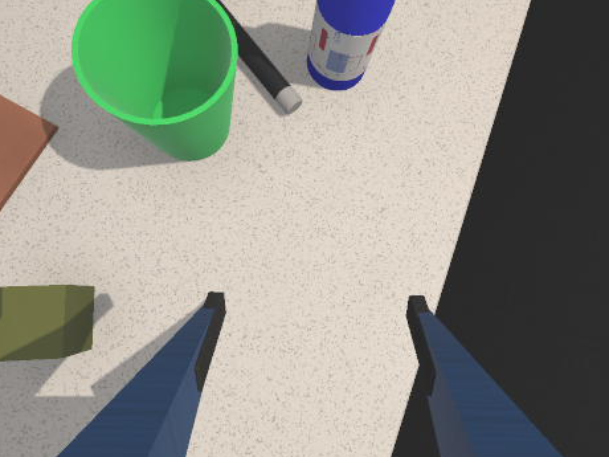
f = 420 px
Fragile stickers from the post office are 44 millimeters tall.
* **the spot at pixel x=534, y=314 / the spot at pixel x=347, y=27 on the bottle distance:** 626 millimeters.
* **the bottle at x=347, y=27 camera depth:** 239 millimeters.
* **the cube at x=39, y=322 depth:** 233 millimeters.
